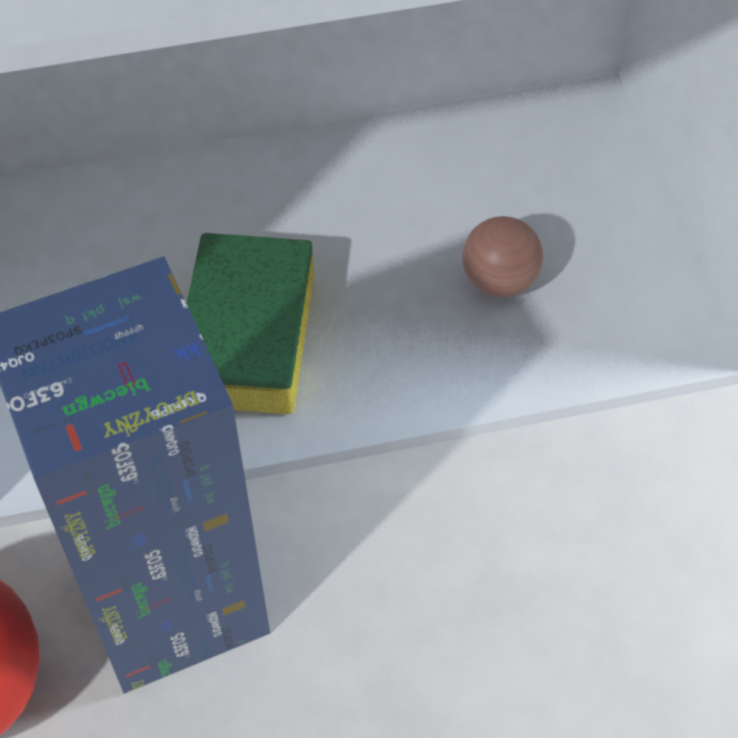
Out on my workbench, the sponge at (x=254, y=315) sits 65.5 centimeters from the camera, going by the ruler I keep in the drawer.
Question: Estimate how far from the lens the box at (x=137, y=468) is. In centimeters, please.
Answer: About 45.8 centimeters.

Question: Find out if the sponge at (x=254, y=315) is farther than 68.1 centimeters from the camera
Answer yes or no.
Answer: No.

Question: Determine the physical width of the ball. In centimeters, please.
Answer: About 3.8 centimeters.

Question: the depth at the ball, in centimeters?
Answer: About 66.4 centimeters.

